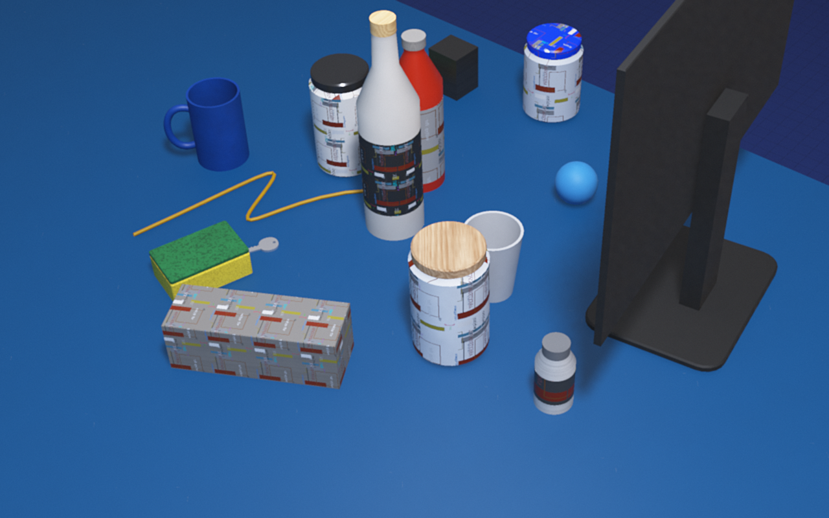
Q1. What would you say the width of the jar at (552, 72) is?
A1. Edge to edge, the jar at (552, 72) spans 0.08 m.

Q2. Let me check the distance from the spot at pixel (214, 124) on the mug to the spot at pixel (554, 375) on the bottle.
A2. A straight line from the spot at pixel (214, 124) on the mug to the spot at pixel (554, 375) on the bottle would be 0.61 m long.

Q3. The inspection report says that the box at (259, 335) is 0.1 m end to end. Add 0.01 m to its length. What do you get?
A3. That would be 0.11 m.

